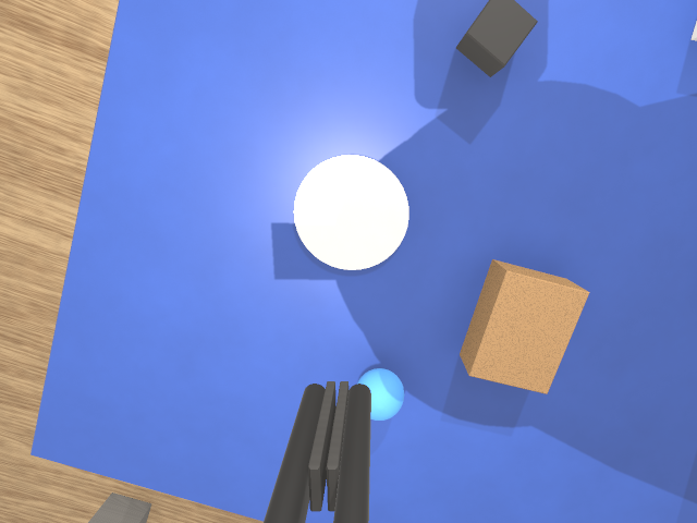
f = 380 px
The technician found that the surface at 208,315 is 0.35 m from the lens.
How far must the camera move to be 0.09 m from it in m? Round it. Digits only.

0.26

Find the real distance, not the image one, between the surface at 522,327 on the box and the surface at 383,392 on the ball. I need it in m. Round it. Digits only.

0.12

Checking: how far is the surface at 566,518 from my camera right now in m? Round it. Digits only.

0.38

